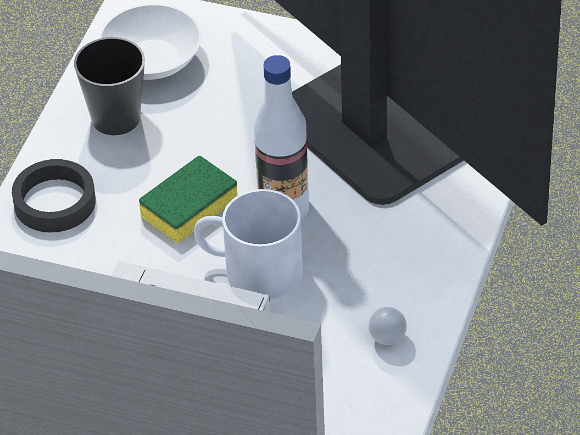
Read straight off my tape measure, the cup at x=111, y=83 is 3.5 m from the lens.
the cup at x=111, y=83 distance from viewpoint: 3.5 m.
